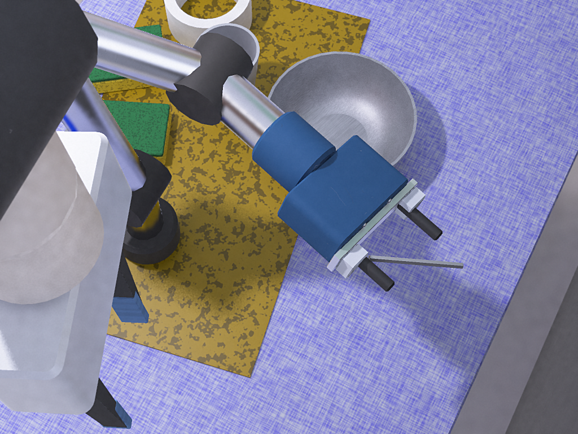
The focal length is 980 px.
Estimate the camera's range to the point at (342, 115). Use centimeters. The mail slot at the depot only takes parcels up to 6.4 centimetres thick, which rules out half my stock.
~110.6 centimetres
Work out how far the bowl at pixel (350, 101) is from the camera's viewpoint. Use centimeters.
~110.9 centimetres
